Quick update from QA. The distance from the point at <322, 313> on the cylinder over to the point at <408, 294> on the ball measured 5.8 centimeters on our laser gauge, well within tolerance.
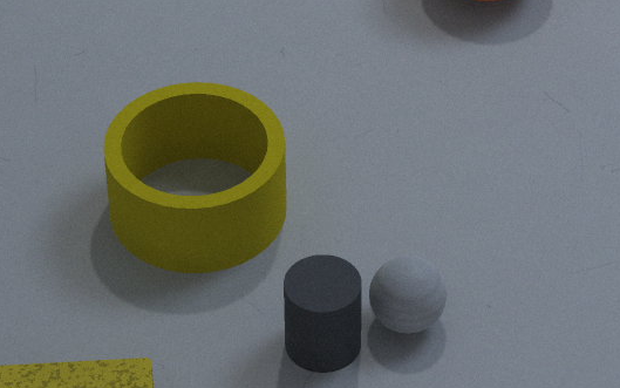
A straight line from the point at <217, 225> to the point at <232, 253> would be 3 centimeters long.
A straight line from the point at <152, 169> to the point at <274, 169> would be 11.3 centimeters long.
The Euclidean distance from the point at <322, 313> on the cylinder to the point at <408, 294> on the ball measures 5.8 centimeters.
